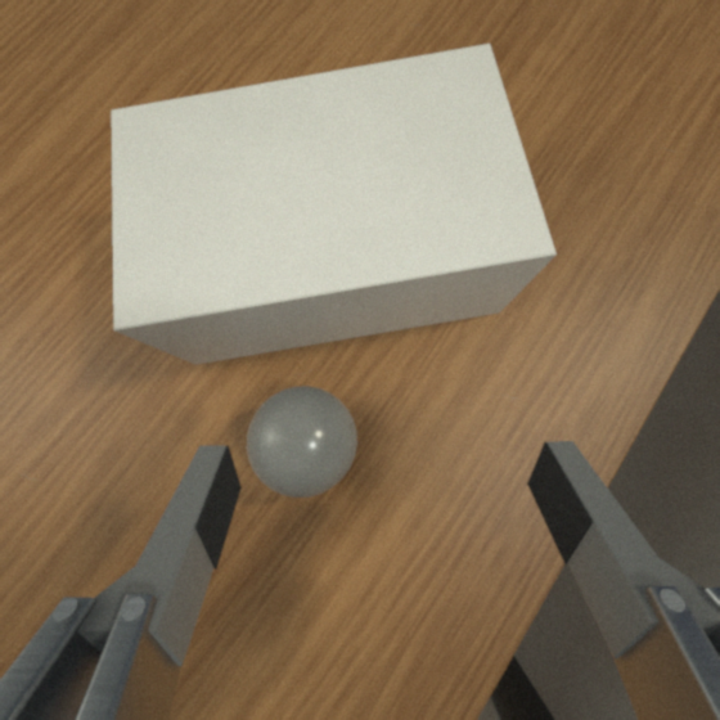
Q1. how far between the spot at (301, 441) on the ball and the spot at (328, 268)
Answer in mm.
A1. 92

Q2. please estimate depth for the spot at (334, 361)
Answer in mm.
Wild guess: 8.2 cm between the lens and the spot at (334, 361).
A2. 265

